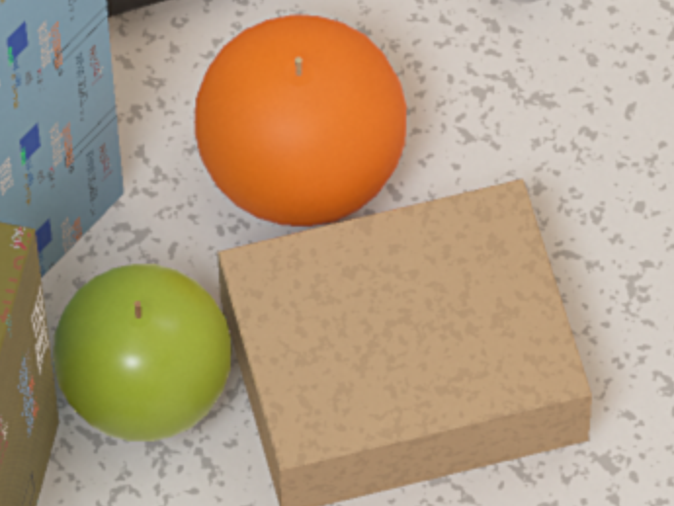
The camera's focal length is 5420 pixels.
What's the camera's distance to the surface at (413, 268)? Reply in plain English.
Around 2.06 m.

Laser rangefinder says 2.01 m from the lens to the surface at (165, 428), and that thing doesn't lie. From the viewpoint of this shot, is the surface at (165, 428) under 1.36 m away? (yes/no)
No

